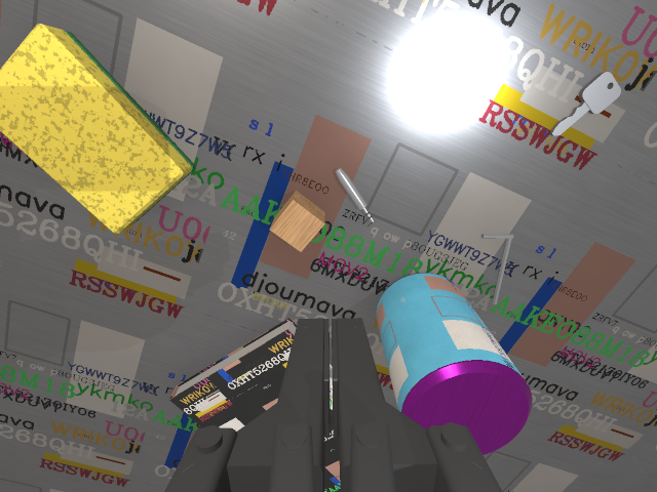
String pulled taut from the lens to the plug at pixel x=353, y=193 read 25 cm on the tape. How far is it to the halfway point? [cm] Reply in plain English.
That would be 12.5 centimetres.
